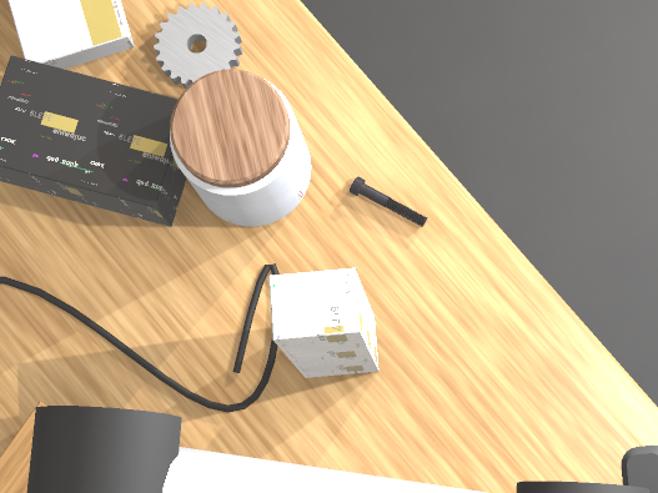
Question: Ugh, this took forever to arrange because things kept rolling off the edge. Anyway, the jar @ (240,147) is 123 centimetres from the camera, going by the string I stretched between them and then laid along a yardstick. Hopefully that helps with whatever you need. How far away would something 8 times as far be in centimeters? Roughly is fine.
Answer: 984 centimetres

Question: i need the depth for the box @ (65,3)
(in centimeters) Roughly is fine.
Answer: 137 centimetres

